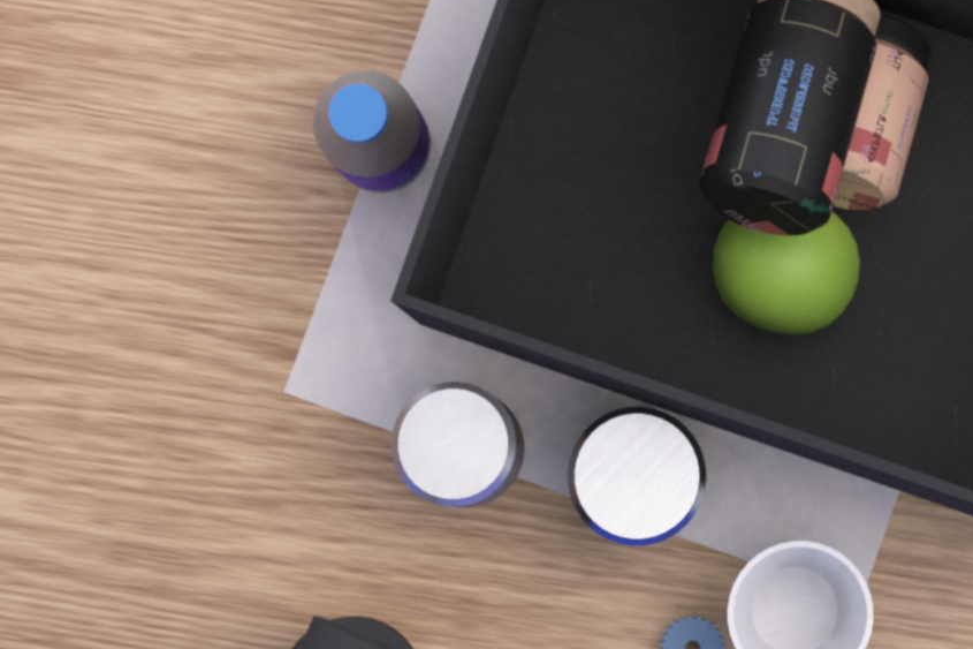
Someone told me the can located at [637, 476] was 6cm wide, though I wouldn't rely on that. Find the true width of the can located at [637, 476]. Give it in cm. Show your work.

Depth ≈ 193.8 cm
Edge pixels: (568, 476), (705, 476)
Size in pixels = 705 − 568 = 137 px
Focal length ≈ 3640 px
True size = depth × size in pixels / focal length = 193.8 × 137 / 3640 = 7.3 cm
